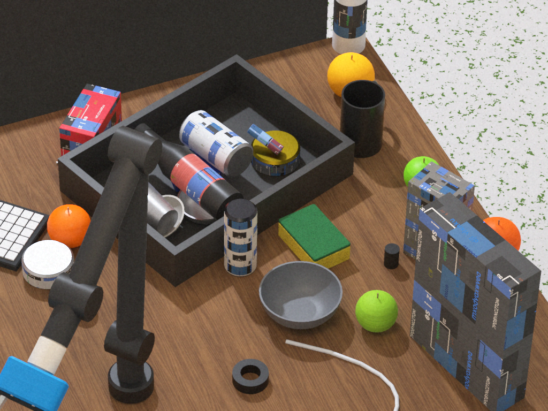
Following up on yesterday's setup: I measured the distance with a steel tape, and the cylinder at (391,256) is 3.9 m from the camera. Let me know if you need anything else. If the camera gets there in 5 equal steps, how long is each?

That comes to 0.78 m.

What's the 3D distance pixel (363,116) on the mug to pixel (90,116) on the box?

Straight line: 0.46 m.

